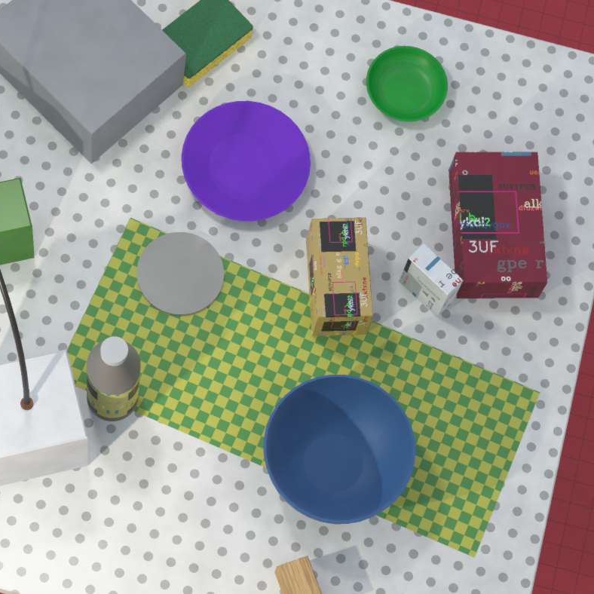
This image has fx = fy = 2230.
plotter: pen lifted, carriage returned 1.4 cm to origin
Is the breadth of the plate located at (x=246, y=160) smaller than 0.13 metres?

no

